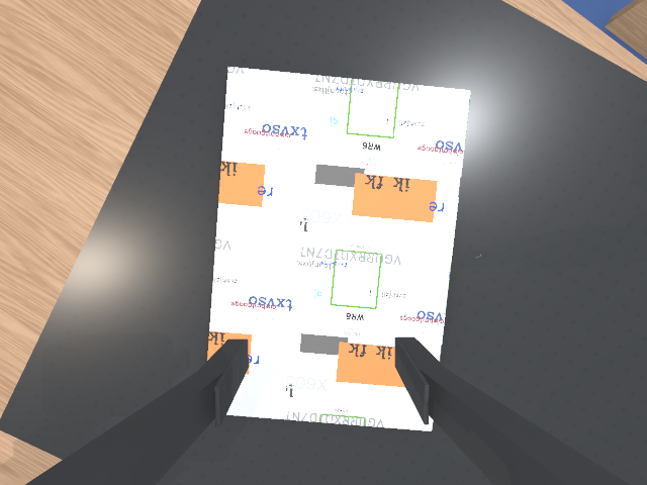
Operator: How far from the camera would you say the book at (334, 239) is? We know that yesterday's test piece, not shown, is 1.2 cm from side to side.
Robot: approximately 23.6 cm
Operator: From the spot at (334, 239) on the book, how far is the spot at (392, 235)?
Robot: approximately 4.2 cm
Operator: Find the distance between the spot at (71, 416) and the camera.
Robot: approximately 25.1 cm
